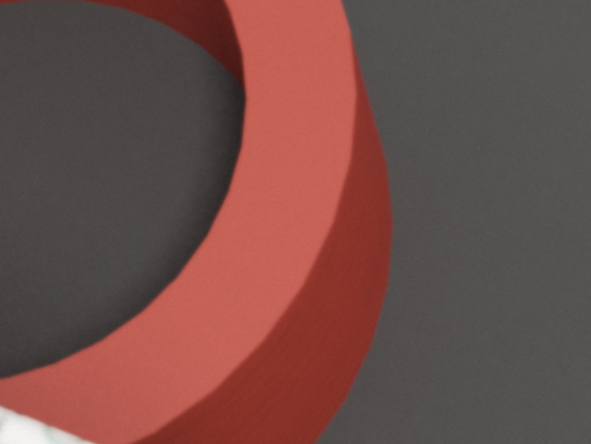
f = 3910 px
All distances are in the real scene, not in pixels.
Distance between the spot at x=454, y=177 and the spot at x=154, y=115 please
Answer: 0.045 m
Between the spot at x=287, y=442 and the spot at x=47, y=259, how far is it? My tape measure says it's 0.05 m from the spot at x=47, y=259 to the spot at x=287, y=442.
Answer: 0.05 m
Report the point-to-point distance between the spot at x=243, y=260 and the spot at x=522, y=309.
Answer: 0.059 m
